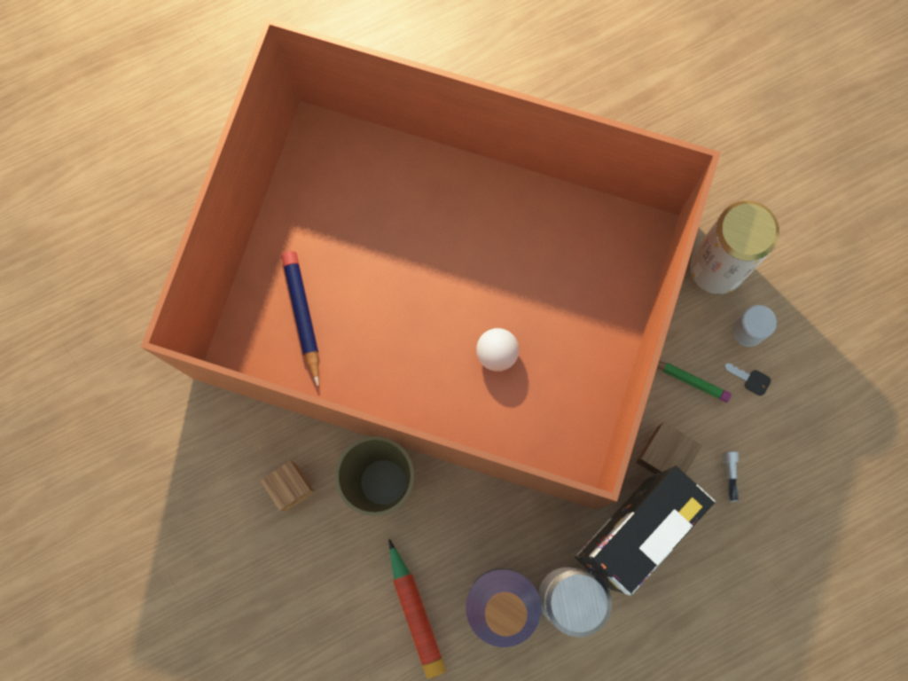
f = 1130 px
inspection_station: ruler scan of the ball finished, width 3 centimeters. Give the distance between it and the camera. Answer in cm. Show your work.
True size = 3.0 cm (as stated)
Edges: (482, 334), (512, 364)
Apparent size = sqrt((512 - 482)^2 + (364 - 334)^2) = 42 px
Distance = focal length * true size / apparent size = 1130 * 3.0 / 42 = 80.7 cm
